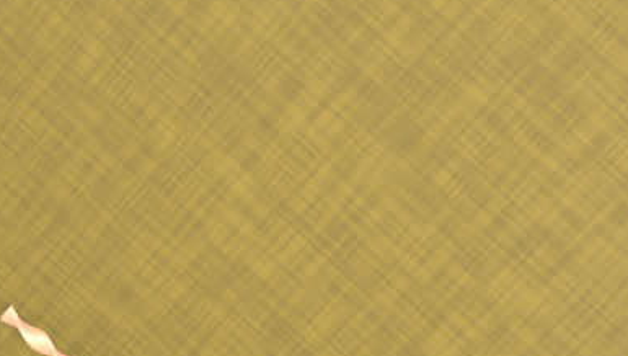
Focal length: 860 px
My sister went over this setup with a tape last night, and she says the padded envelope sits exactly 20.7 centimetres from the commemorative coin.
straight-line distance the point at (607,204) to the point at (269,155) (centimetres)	7
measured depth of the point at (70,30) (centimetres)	18.6
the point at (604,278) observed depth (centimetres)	17.2
